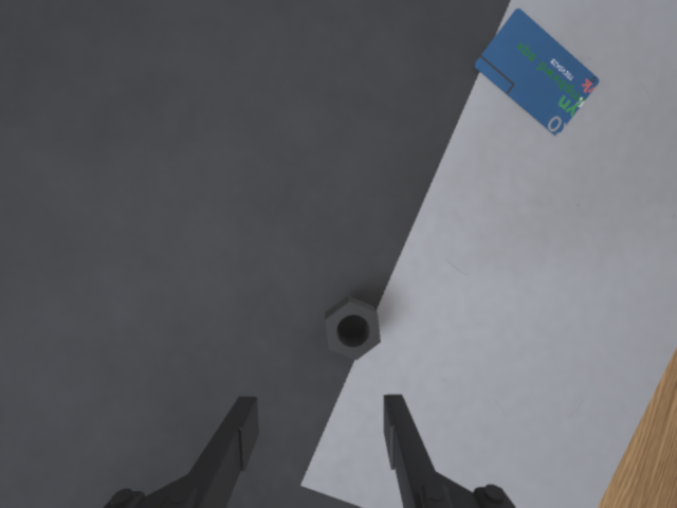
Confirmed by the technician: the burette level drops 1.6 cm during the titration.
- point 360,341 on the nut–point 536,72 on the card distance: 24.5 cm
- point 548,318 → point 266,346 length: 23 cm
